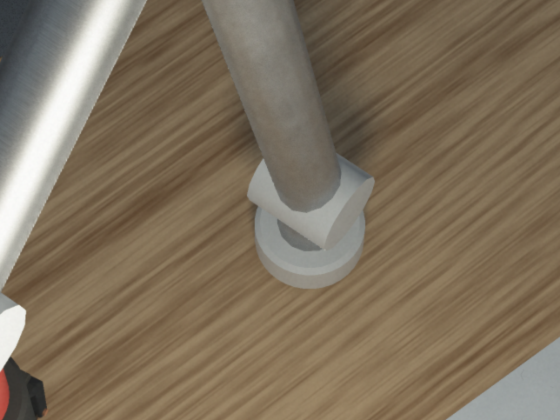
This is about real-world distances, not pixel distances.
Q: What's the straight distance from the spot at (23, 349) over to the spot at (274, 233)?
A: 0.2 m
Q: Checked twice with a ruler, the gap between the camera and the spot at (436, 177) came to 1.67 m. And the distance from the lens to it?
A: 1.67 m
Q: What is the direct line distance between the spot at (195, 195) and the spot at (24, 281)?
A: 0.14 m
